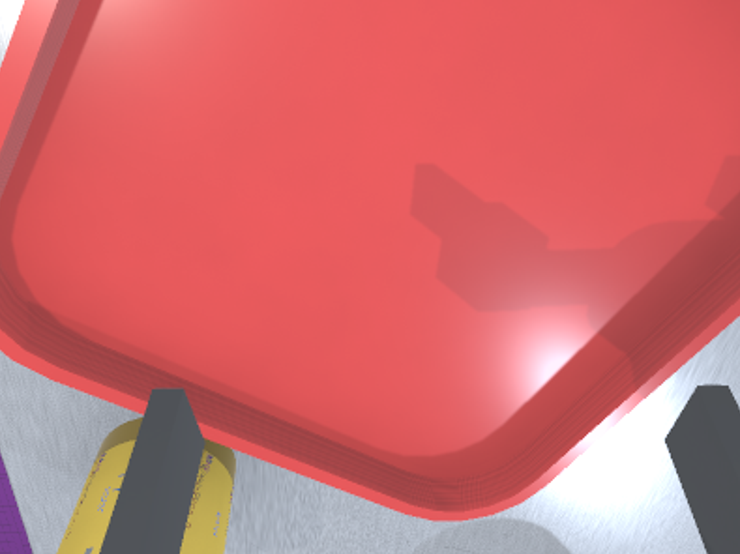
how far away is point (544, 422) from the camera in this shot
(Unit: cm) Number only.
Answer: 30.8
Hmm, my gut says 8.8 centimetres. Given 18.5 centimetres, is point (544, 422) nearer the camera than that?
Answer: No
